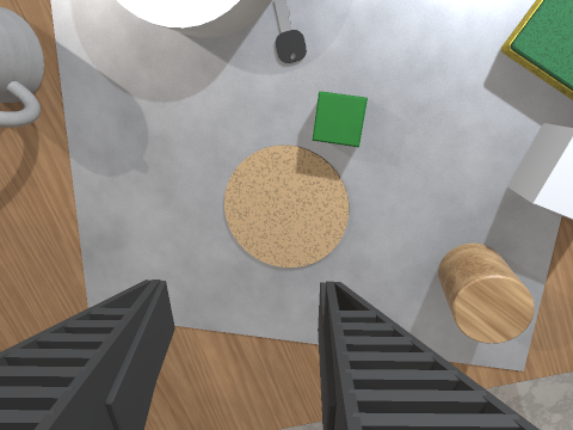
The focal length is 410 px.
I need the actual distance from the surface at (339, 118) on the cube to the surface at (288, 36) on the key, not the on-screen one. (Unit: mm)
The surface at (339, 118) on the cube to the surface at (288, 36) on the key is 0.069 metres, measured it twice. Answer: 69mm
